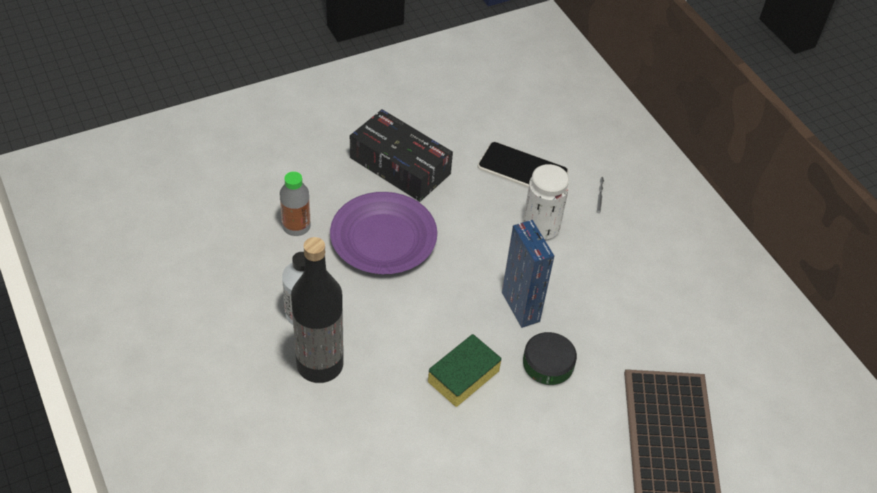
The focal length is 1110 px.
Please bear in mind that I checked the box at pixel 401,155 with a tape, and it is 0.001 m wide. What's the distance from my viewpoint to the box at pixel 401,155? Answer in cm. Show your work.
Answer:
0.001 m can't be right, so I'll go by the picture.
Actual size ≈ 10.9 cm
Opposite edges: (384, 179), (415, 129)
Size in the image = √((415 - 384)² + (179 - 129)²) = 59 px
Depth = focal length × actual size / size in the image = 1110 × 10.9 / 59 = 205.1 cm
